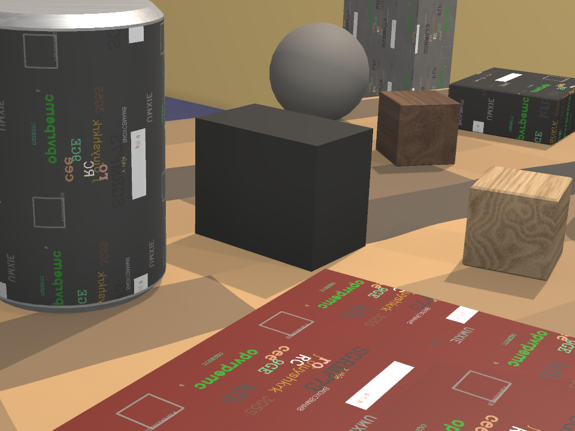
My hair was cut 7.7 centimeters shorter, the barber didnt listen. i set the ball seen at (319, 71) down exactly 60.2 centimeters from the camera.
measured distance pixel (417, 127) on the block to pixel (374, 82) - 136.4 centimeters
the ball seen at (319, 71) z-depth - 60.2 centimeters
